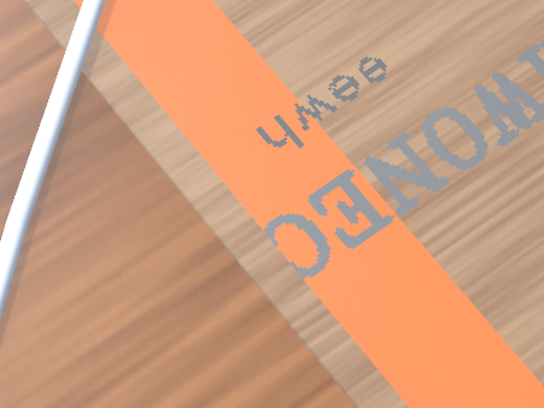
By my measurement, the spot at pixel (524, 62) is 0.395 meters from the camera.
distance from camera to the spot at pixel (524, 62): 0.395 meters
